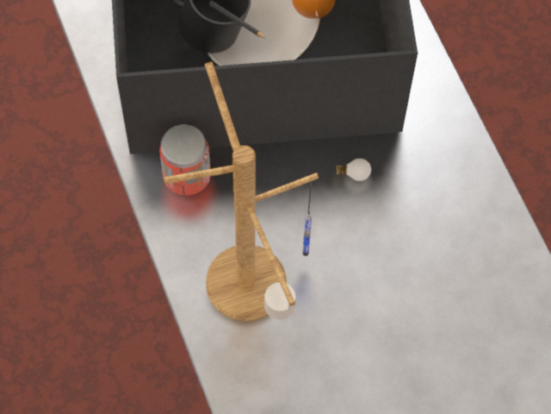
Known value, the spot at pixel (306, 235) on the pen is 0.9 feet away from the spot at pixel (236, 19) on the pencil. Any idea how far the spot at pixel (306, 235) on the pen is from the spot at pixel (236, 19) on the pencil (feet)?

0.9 feet

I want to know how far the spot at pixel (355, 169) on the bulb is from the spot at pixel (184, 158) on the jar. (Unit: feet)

0.7 feet

